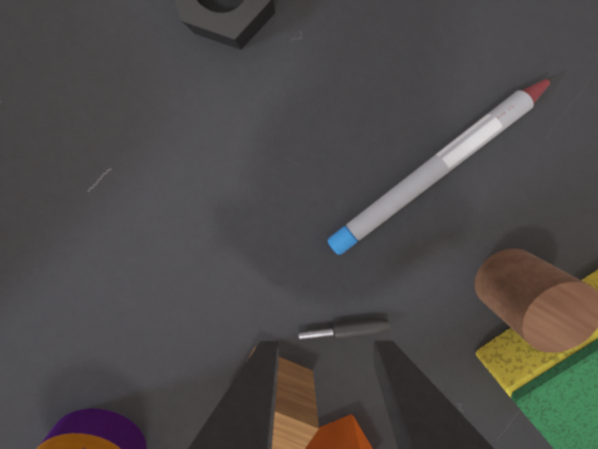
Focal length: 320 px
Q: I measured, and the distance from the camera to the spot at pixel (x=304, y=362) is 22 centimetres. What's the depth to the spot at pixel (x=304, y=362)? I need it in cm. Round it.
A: 22 centimetres
